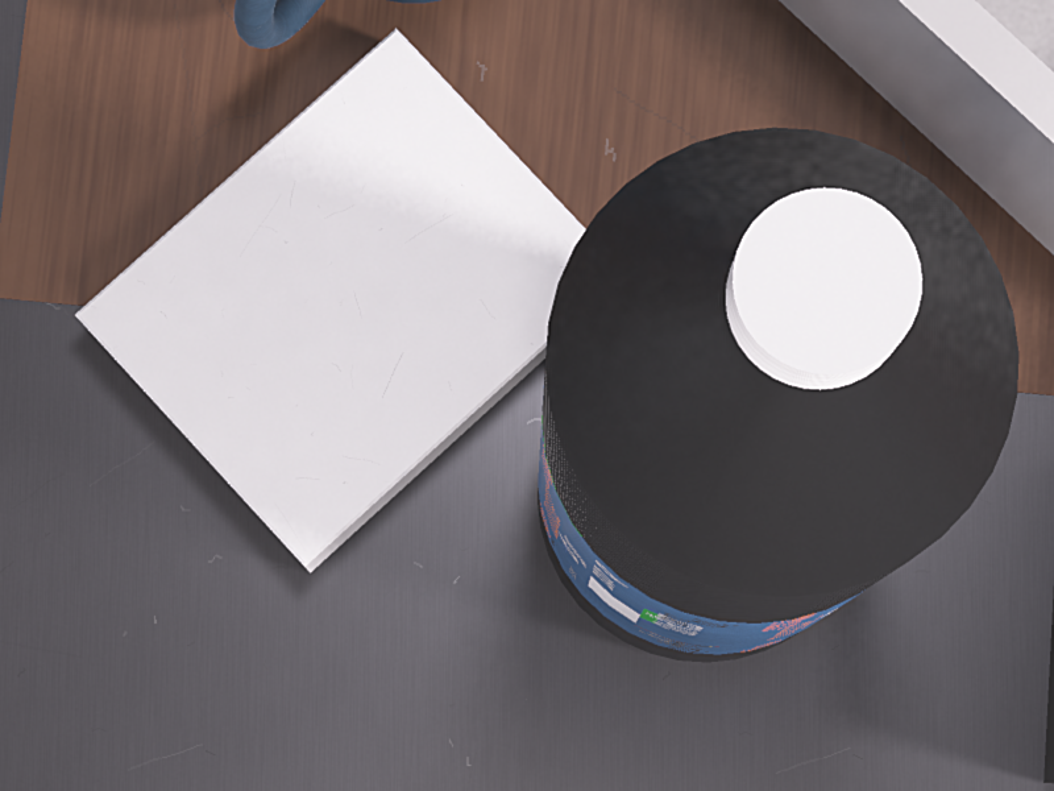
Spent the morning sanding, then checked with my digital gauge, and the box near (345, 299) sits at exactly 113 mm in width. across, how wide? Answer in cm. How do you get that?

Physical size ≈ 11.3 cm (given)
There's nothing to calculate: the width is 11.3 cm.
